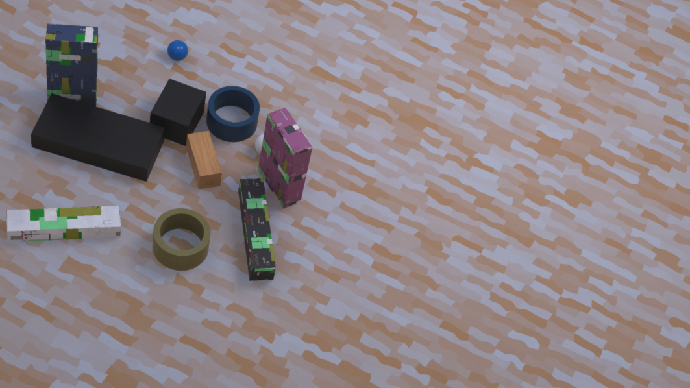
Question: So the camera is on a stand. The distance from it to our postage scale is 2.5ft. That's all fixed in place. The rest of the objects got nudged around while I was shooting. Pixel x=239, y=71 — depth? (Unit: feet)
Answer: about 9.1ft

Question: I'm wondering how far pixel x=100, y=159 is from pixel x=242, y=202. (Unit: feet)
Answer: about 0.9ft

